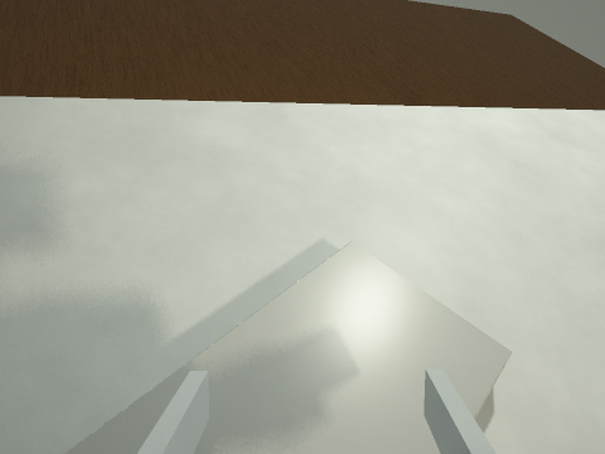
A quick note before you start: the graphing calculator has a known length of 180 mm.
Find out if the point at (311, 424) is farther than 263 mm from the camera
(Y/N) N
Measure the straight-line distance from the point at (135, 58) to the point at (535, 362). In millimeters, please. 2716 mm
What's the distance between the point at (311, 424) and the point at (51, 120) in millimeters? 270 mm
